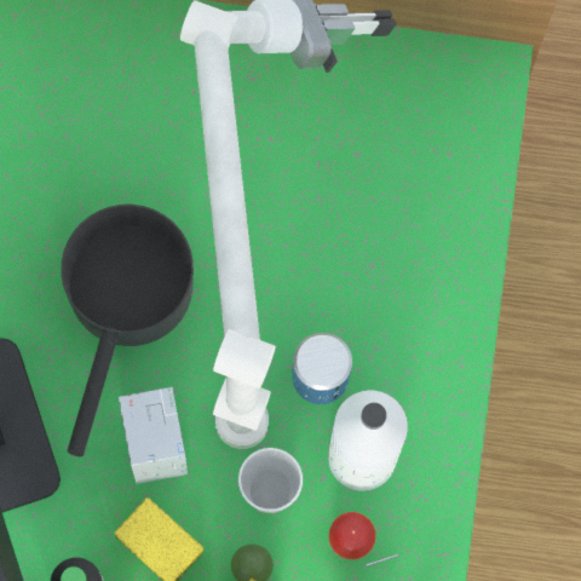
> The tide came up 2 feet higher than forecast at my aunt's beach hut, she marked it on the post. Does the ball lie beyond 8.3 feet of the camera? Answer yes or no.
Yes
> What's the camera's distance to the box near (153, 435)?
About 10.3 feet
